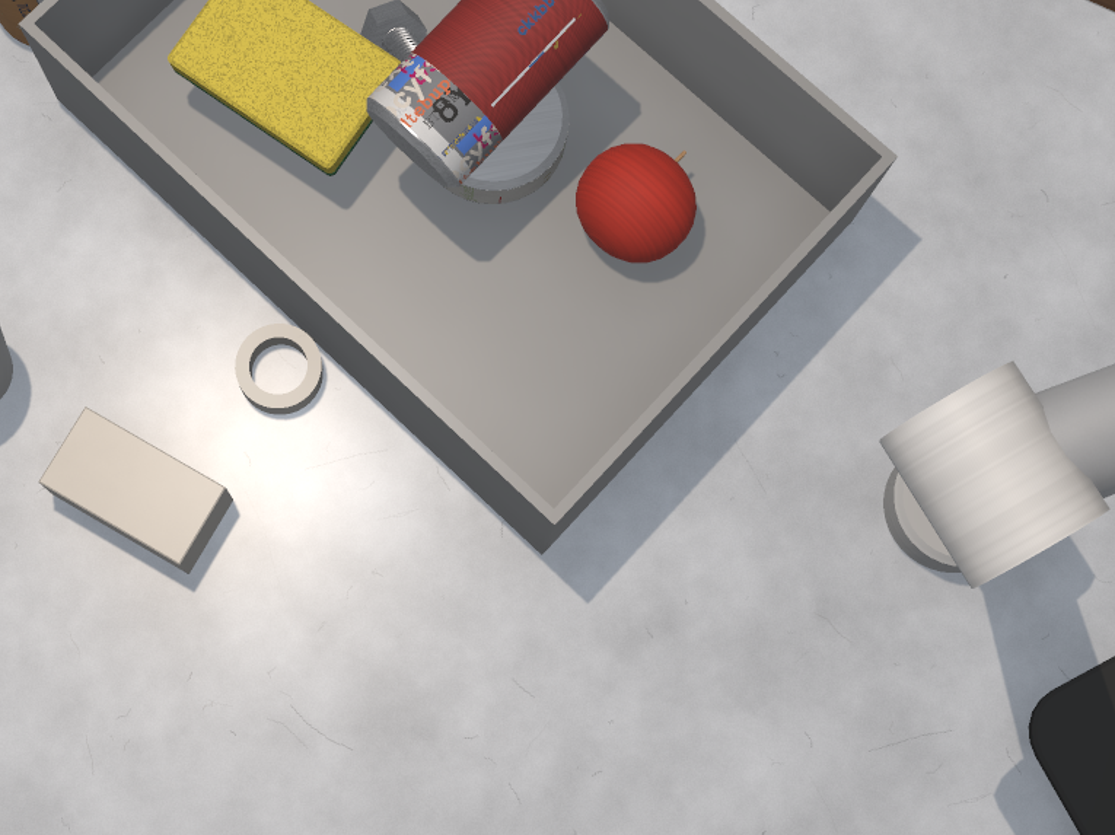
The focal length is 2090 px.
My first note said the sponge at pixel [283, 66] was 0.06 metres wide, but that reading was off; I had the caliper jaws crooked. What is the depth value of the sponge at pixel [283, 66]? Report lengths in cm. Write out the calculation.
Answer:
Actual size ≈ 7.4 cm
Edge pixels: (248, 121), (322, 10)
Size in the image = √((322 − 248)² + (121 − 10)²) = 133 px
Distance from the camera = focal length × actual size ÷ size in the image = 2090 × 7.4 ÷ 133 = 116.3 cm
